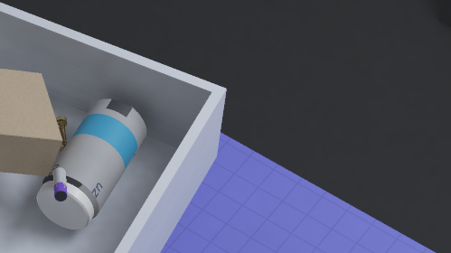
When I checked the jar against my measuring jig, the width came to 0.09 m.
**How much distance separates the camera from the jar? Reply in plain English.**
The scene depth at the jar is 2.34 m.

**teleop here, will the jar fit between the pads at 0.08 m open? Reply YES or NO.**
NO.

